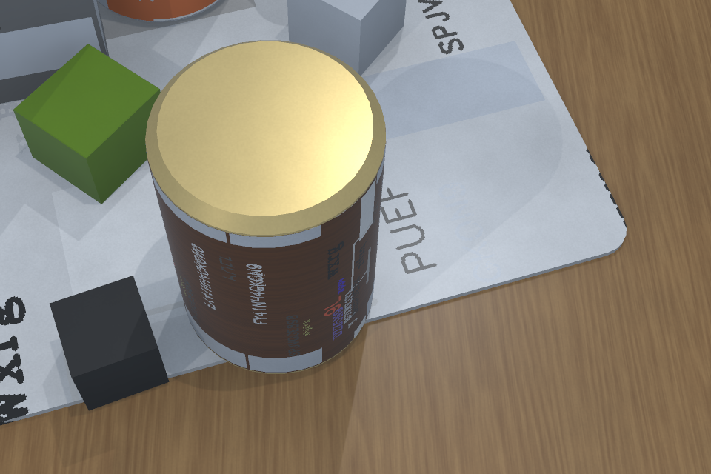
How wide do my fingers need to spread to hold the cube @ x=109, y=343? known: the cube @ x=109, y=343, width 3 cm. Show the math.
True size = 3.0 cm (your figure)
No estimate is needed, so the answer is 3.0 cm.
